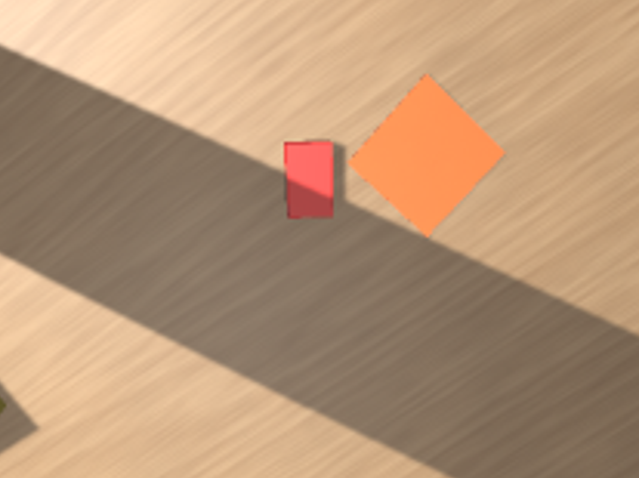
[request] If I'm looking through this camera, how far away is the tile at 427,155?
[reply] 43.9cm
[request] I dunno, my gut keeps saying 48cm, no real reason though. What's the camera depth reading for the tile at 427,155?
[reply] 43.9cm
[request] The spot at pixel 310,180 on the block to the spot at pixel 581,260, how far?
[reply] 18.3cm
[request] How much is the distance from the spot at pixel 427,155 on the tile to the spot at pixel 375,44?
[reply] 7cm
